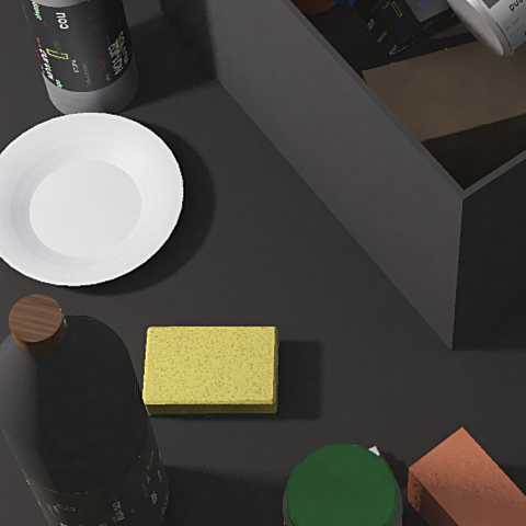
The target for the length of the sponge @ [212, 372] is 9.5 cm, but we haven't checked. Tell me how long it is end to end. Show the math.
Depth: about 123.3 cm
Edge pixels: (145, 372), (277, 372)
Apparent span = 277 - 145 = 132 px
Focal length: about 1680 px
Actual span = depth * apparent span / focal length = 123.3 * 132 / 1680 = 9.7 cm
